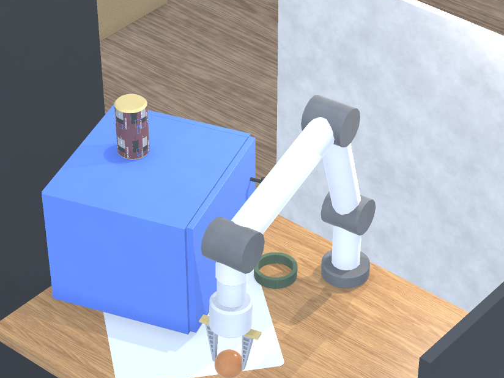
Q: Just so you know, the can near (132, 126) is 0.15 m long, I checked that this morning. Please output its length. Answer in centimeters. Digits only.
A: 15
